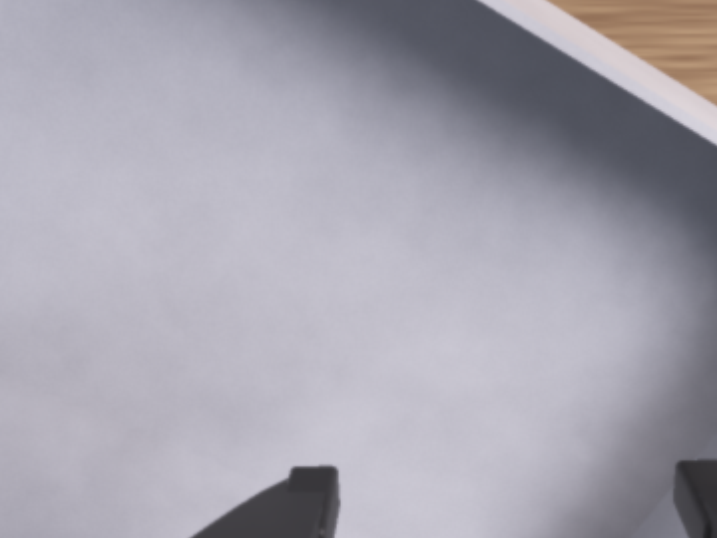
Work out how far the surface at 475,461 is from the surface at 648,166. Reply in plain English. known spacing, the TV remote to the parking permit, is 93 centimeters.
A straight line from the surface at 475,461 to the surface at 648,166 would be 9.7 centimeters long.

